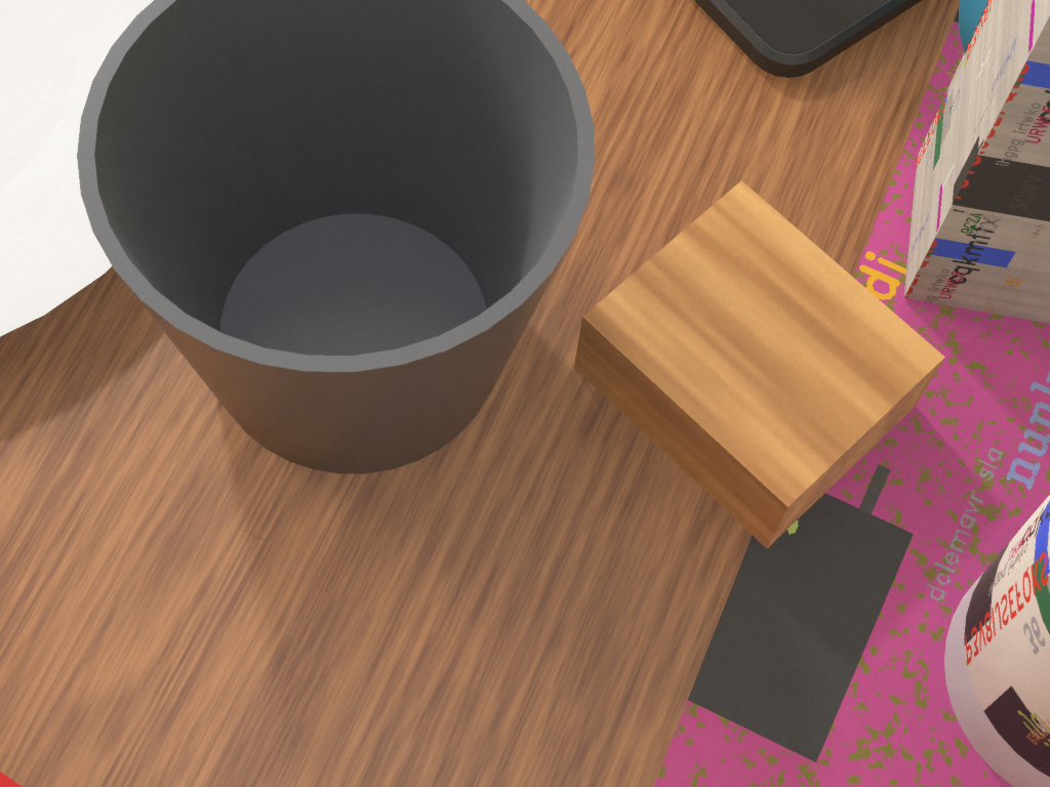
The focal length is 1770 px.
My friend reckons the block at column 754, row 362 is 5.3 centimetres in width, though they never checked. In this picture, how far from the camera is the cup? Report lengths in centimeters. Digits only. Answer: 38.6
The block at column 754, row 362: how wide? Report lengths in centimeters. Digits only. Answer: 5.9
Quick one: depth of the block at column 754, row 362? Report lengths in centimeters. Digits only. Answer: 35.5
